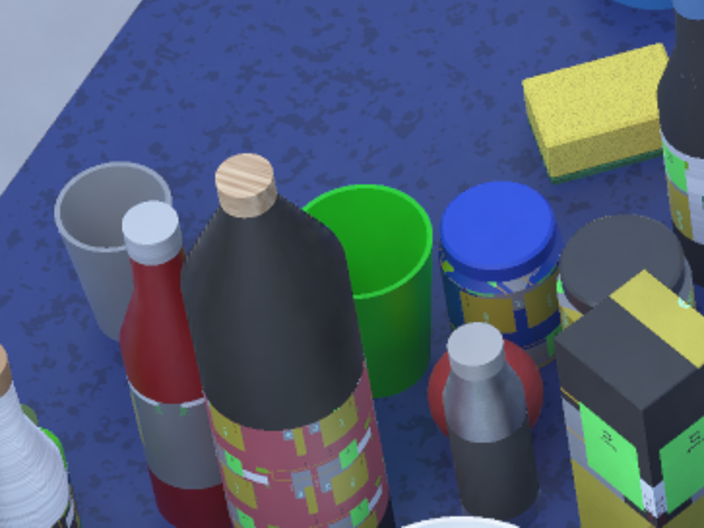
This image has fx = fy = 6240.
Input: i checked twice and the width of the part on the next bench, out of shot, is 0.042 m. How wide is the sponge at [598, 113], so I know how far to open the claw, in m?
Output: 0.07 m
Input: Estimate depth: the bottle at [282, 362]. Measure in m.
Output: 3.25 m
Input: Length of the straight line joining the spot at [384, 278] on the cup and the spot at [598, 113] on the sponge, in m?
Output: 0.16 m
